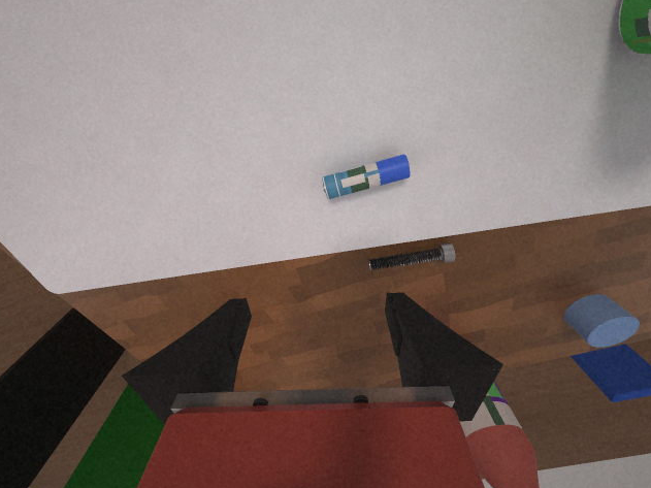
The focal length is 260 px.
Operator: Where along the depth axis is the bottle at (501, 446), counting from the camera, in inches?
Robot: 9.4 inches
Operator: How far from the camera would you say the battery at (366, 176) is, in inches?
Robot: 7.8 inches
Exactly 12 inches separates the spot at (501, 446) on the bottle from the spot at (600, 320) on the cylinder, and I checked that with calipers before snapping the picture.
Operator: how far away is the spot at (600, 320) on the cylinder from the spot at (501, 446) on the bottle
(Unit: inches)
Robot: 12 inches
